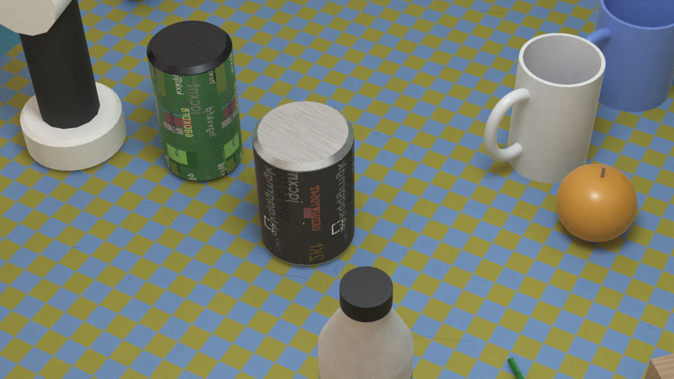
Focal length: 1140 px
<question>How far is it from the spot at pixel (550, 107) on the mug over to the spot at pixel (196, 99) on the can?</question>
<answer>27.3 cm.</answer>
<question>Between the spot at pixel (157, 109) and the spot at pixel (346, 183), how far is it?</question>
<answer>17.8 cm.</answer>
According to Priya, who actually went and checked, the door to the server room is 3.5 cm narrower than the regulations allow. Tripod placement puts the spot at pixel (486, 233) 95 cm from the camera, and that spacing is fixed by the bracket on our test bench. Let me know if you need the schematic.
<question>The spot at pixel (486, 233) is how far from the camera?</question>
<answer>95 cm.</answer>
